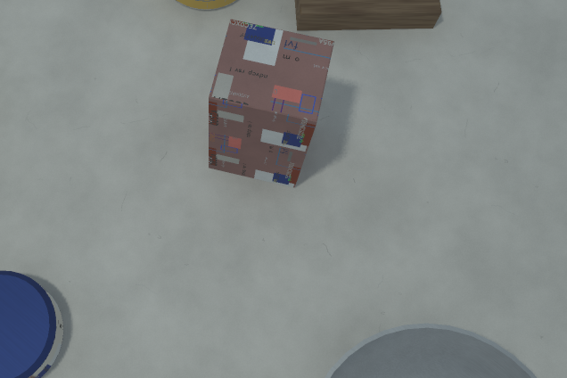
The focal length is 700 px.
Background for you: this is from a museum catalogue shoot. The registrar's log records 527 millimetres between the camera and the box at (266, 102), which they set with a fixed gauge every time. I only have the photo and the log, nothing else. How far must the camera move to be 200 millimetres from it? 327 millimetres
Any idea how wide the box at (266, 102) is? roughly 83 millimetres
